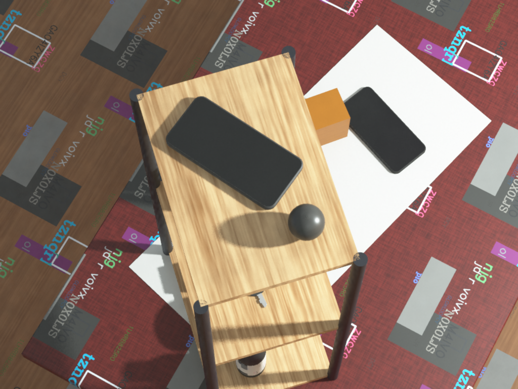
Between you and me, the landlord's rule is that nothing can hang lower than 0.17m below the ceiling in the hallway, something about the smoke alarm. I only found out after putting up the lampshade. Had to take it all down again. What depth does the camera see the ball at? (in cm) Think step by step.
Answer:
Physical size ≈ 4.2 cm
Endpoints: (288, 222), (325, 222)
Apparent size = 325 − 288 = 37 px
Focal length ≈ 1390 px
Depth = focal length × physical size ÷ apparent size = 1390 × 4.2 ÷ 37 = 157.8 cm
